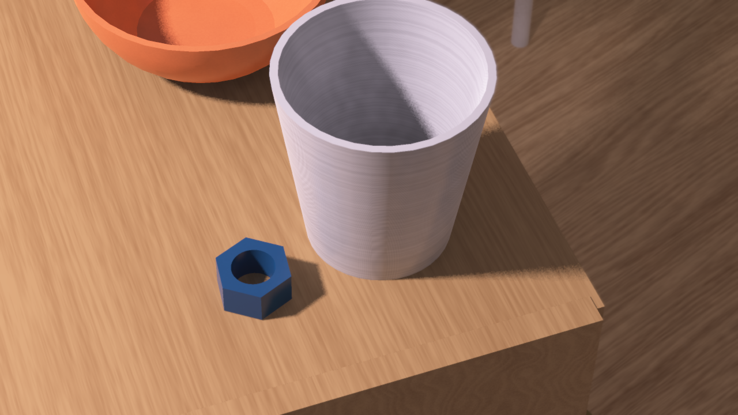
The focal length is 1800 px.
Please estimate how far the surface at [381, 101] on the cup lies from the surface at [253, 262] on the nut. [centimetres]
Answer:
The distance from the surface at [381, 101] on the cup to the surface at [253, 262] on the nut is 7.9 centimetres.
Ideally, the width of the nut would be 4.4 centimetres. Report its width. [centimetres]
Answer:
The nut has a width of 2.7 centimetres.
